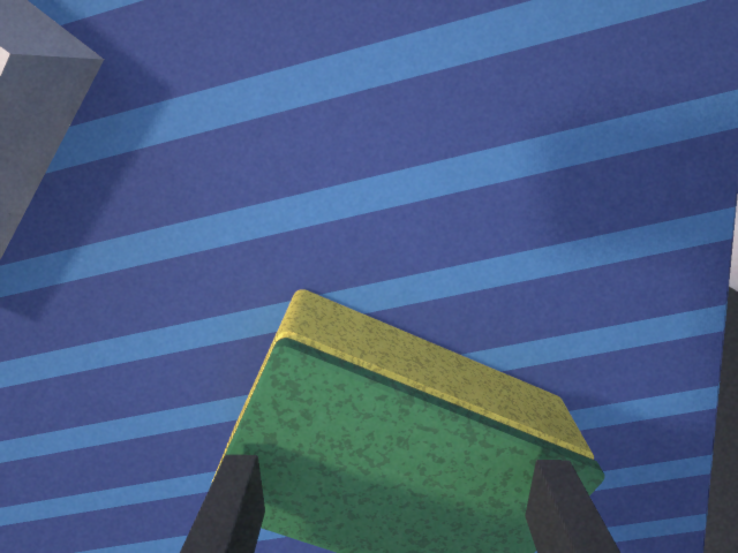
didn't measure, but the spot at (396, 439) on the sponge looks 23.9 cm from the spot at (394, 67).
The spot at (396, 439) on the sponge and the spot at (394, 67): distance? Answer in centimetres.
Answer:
9.9 cm.
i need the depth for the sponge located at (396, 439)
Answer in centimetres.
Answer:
12.2 cm.
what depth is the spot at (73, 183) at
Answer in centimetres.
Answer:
13 cm.
